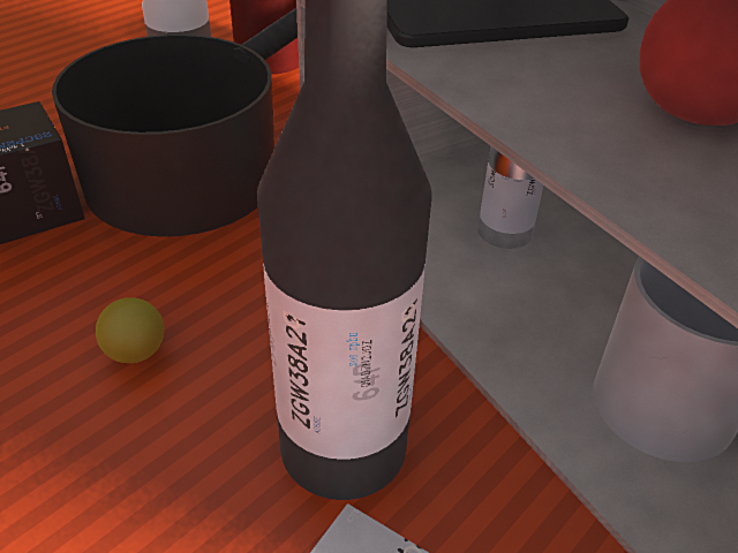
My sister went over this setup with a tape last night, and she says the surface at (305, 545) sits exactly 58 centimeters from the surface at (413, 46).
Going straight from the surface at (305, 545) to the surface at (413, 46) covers 58 centimeters.
